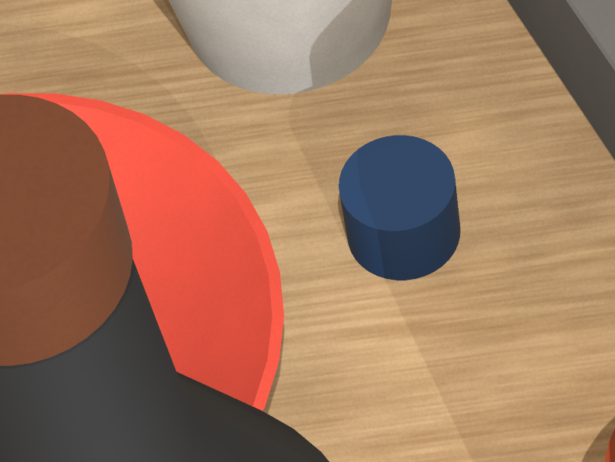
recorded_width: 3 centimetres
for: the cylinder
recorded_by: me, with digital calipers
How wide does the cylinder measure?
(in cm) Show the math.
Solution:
Actual size ≈ 3.0 cm (as stated)
There's nothing to calculate: the width is 3.0 cm.
